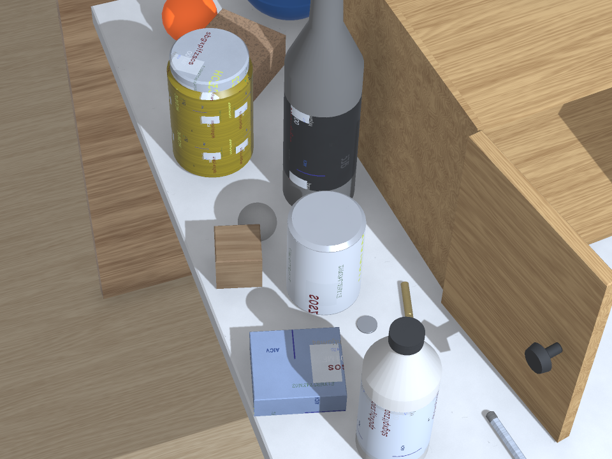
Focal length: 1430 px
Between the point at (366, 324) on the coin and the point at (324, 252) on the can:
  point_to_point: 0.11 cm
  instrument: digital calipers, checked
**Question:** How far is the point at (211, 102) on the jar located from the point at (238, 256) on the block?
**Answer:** 0.16 m

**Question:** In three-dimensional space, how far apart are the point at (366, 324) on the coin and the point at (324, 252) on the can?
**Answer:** About 0.11 m, going by the photo. Is 0.11 cm a typo?

